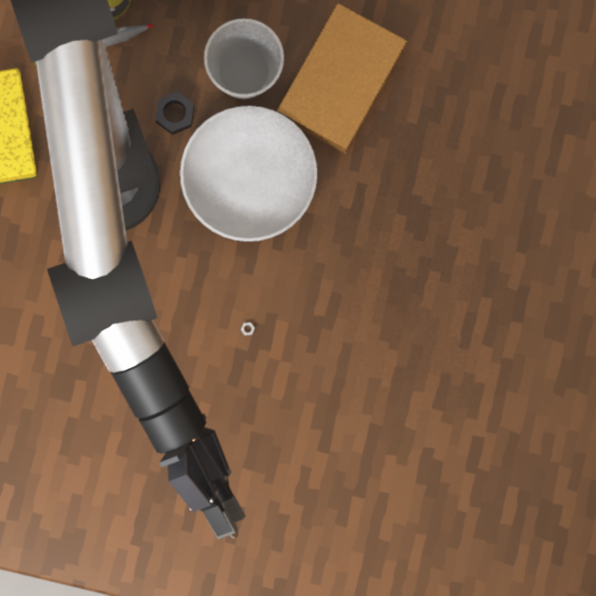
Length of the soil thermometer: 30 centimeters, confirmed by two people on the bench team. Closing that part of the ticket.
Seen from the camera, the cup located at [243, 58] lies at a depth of 411 centimeters.
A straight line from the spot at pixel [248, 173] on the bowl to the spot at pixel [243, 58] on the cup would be 13 centimeters long.
